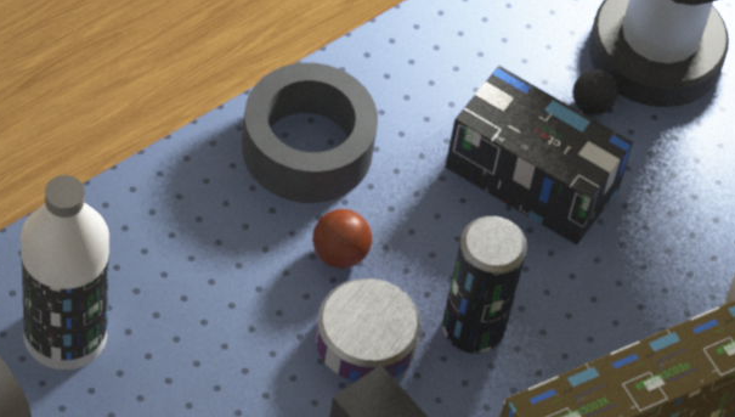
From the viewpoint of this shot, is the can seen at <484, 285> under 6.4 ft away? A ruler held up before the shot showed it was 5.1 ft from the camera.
yep
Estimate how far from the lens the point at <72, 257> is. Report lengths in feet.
4.9
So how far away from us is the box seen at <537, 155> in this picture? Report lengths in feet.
5.4
